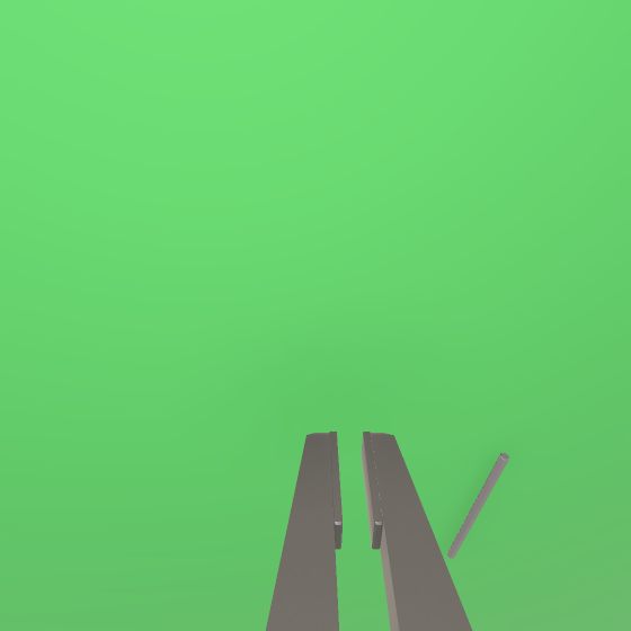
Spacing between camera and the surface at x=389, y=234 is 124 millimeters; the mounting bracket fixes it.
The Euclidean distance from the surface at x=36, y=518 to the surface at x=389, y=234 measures 141 millimeters.
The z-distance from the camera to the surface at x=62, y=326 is 127 millimeters.
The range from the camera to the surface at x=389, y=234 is 124 millimeters.
